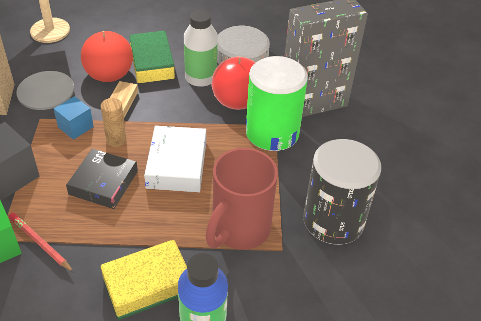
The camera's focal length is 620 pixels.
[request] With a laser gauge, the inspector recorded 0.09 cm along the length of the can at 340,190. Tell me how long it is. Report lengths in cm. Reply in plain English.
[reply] I think there's been a mix-up: it looks like 12.5 cm, not 0.09 cm.
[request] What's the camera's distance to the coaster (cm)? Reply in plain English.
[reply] 92.7 cm from the camera.
